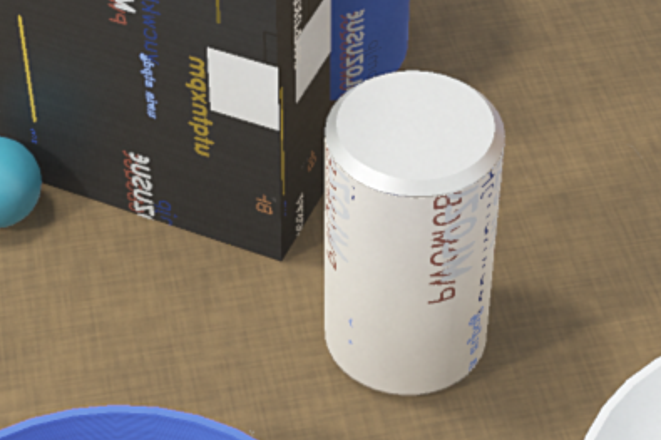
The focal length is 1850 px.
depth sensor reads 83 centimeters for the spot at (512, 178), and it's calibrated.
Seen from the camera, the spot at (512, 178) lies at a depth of 83 centimeters.
